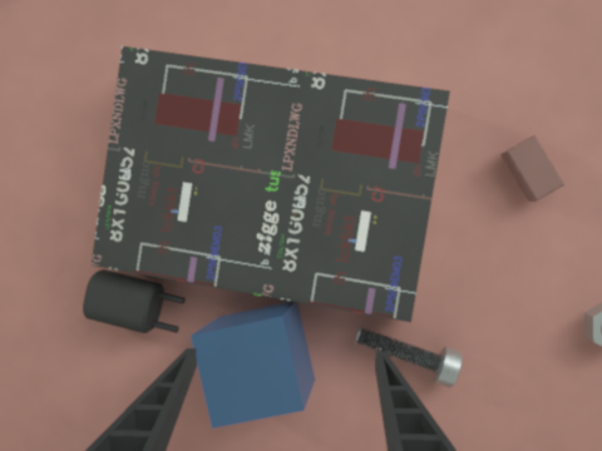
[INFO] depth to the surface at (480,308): 32.4 cm
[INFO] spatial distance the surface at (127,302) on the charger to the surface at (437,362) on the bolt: 19.3 cm
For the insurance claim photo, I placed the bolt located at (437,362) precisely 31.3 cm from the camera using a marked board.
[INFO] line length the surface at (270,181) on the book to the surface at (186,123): 6.1 cm
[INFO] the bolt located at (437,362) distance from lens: 31.3 cm
